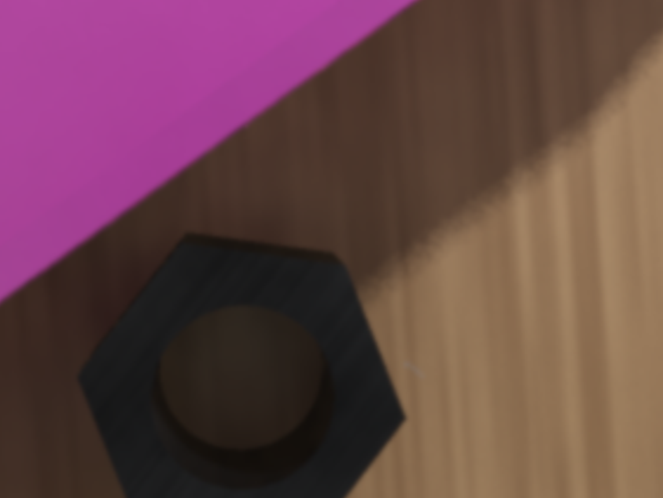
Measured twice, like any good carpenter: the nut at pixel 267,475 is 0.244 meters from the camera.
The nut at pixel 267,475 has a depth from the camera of 0.244 meters.
